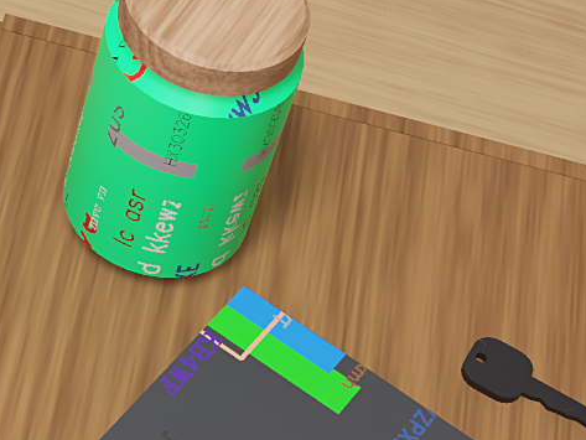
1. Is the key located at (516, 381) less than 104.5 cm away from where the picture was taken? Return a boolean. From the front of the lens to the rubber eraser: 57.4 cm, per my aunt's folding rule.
true
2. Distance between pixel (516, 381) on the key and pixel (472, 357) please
1.6 cm
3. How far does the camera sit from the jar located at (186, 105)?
70.7 cm
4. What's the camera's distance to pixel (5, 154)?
79.2 cm
